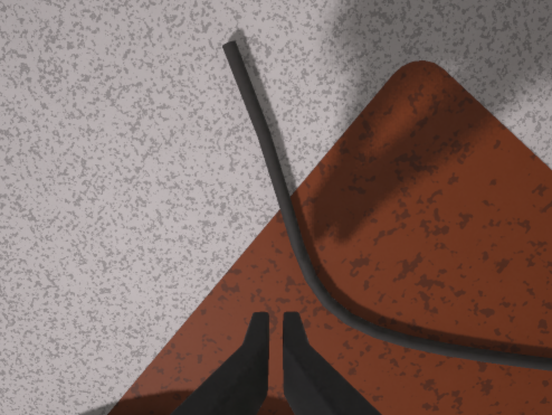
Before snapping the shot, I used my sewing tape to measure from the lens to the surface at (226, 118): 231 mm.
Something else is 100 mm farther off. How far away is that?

Going by the figure you gave, it's 331 mm.

